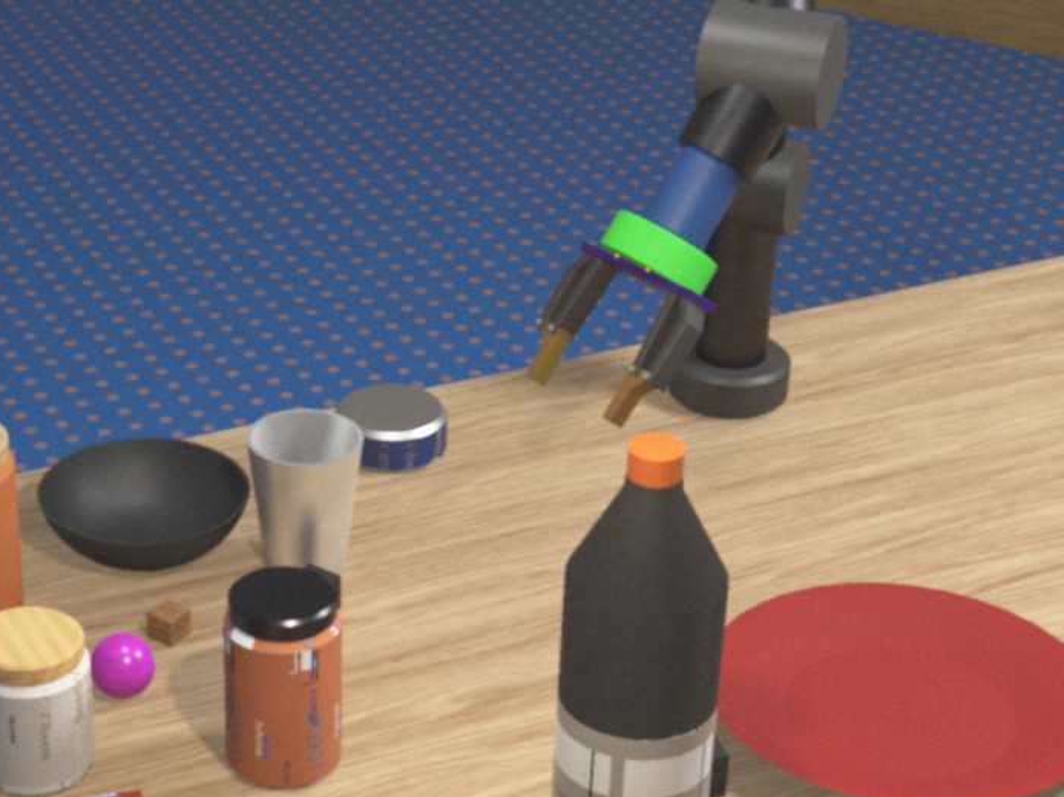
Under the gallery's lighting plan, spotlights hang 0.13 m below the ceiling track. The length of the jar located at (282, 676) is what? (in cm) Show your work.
Distance ≈ 161.8 cm
Opposite edges: (282, 566), (282, 788)
Span in the image = 788 - 566 = 222 px
Focal length ≈ 2630 px
True span = distance * span in the image / focal length = 161.8 * 222 / 2630 = 13.7 cm
